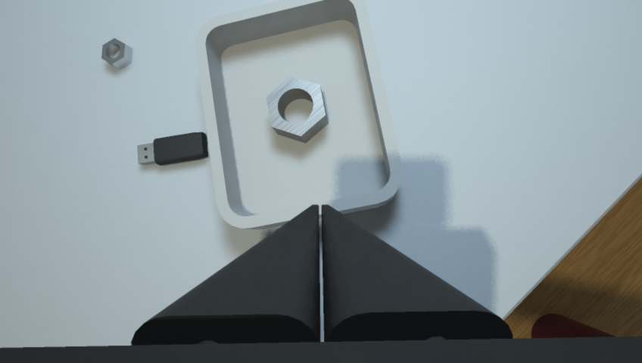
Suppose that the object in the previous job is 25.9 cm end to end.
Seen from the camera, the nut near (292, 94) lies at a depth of 23 cm.
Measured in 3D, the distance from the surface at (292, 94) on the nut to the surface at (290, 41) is 4 cm.
